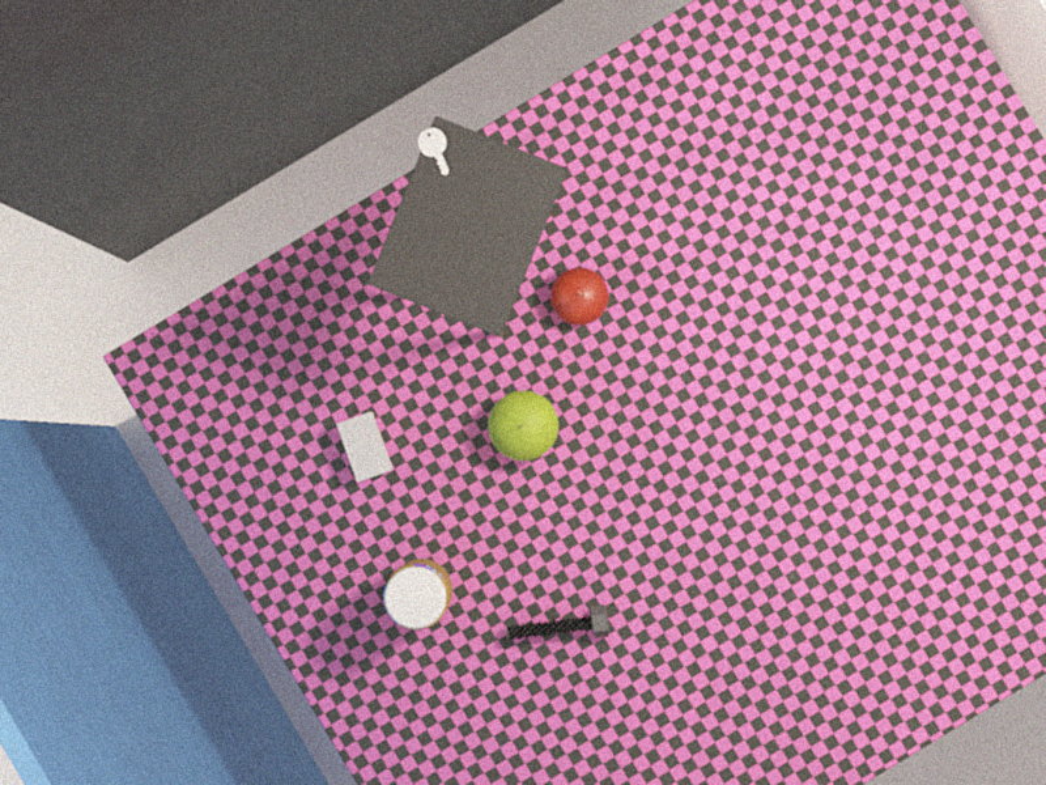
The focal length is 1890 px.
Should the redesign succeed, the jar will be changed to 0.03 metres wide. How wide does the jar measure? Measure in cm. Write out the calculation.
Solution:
Distance from the camera ≈ 200.2 cm
Endpoints: (392, 619), (443, 568)
Size in pixels = √((443 - 392)² + (619 - 568)²) = 72 px
Real size = distance from the camera × size in pixels / focal length = 200.2 × 72 / 1890 = 7.6 cm
